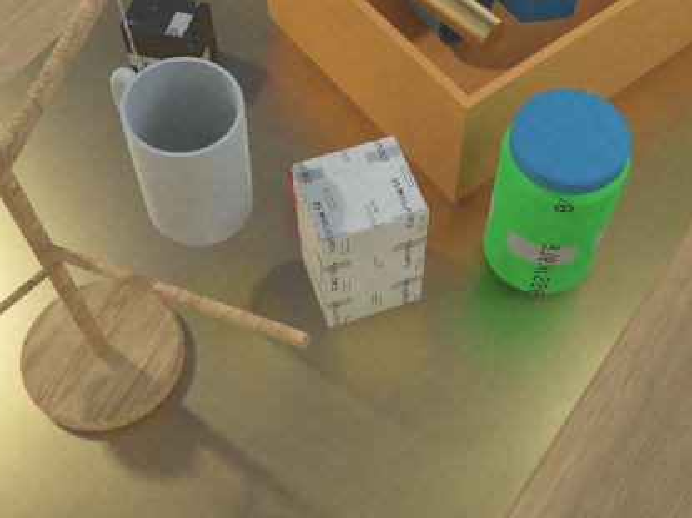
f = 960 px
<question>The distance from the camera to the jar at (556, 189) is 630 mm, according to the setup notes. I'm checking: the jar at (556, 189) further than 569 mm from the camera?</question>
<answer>yes</answer>
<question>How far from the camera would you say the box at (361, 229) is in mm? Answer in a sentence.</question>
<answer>That's 635 mm.</answer>
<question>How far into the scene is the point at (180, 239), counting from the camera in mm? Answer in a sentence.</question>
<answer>That's 684 mm.</answer>
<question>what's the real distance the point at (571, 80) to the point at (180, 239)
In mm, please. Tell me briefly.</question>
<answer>Straight line: 335 mm.</answer>
